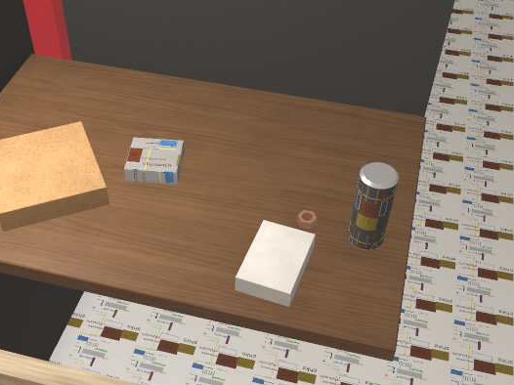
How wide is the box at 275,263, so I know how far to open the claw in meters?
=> About 0.084 metres across.
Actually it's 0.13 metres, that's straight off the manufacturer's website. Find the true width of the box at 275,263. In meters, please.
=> 0.13 metres
